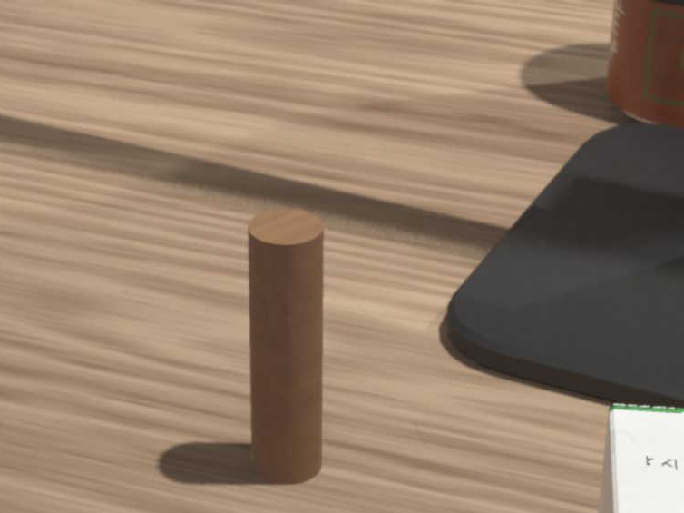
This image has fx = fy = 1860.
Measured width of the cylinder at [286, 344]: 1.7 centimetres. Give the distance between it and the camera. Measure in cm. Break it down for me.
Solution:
Real size = 1.7 cm (your figure)
Edges: (249, 346), (322, 346)
Size in the image = 322 - 249 = 73 px
Distance from the camera = focal length × real size / size in the image = 1860 × 1.7 / 73 = 43.3 cm
